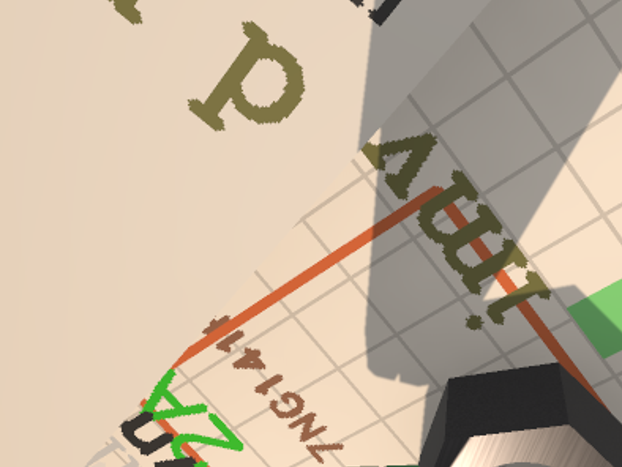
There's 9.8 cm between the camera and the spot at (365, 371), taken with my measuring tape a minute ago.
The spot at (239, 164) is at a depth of 6.2 cm.
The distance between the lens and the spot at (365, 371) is 9.8 cm.
